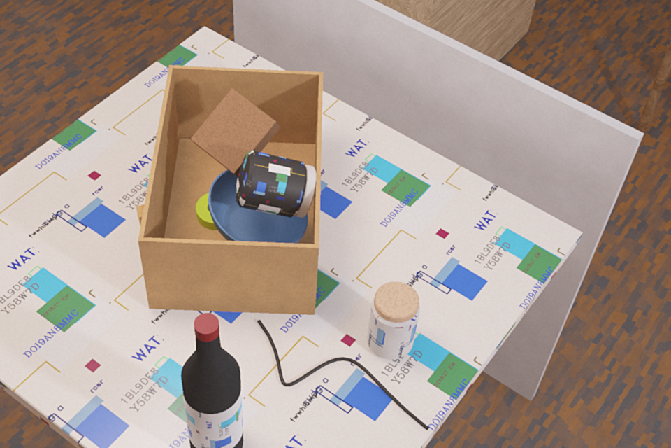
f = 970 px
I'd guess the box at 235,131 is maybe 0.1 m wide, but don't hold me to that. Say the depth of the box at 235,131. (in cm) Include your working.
Real size ≈ 10.1 cm
Edges: (212, 113), (259, 151)
Size in the image = √((259 - 212)² + (151 - 113)²) = 60 px
Distance = focal length × real size / size in the image = 970 × 10.1 / 60 = 163.3 cm
